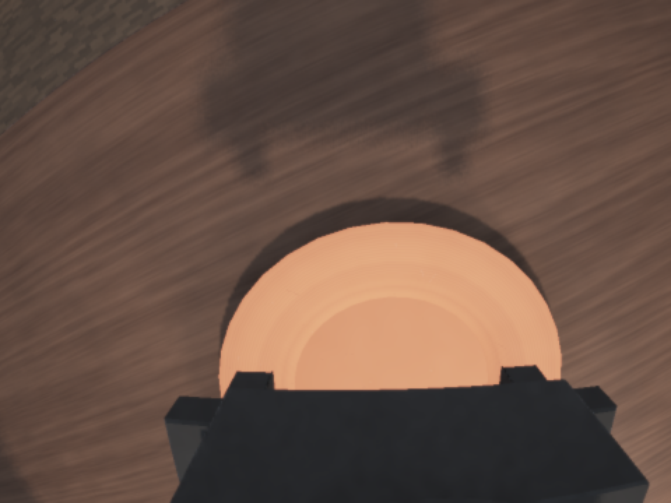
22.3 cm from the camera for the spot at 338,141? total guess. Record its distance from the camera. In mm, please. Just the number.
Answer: 248
